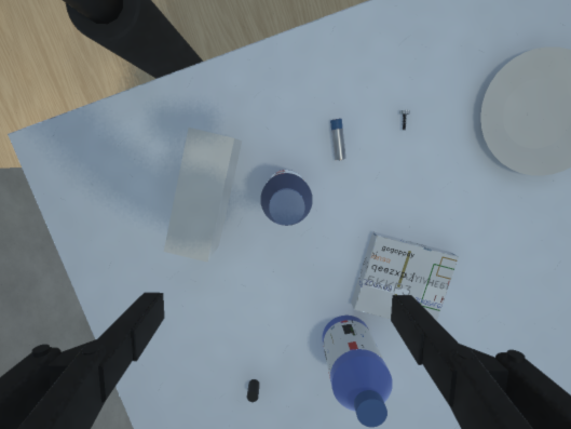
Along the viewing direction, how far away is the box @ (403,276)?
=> 44.6 centimetres
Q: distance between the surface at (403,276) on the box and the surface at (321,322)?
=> 12.7 centimetres
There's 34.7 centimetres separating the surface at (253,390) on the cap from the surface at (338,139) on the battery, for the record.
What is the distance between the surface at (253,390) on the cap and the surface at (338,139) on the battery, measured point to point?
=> 34.7 centimetres
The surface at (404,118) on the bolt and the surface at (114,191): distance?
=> 38.3 centimetres
